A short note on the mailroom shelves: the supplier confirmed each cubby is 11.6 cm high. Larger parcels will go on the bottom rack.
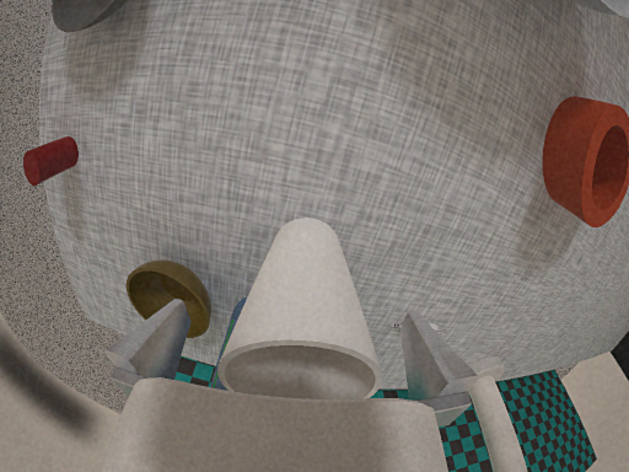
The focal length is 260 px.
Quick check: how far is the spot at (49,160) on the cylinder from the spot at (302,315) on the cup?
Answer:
22.2 cm
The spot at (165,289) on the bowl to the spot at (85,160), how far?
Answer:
14.3 cm
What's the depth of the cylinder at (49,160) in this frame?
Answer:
11.7 cm
